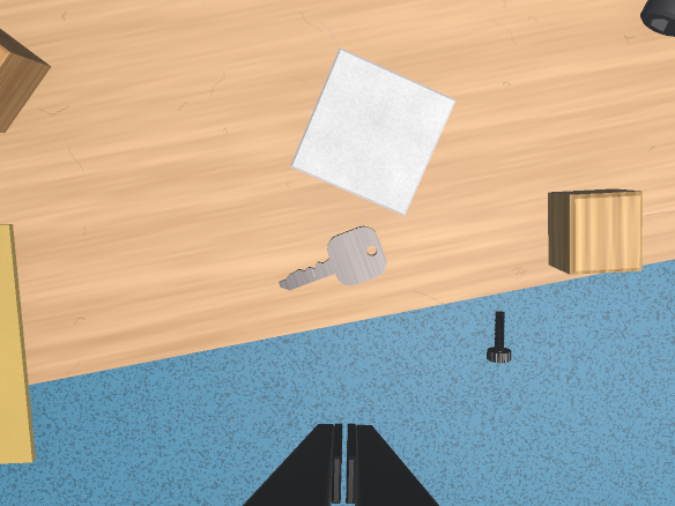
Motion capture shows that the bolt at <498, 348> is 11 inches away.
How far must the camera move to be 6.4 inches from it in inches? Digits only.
4.6

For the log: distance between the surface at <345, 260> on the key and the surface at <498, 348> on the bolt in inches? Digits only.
3.2

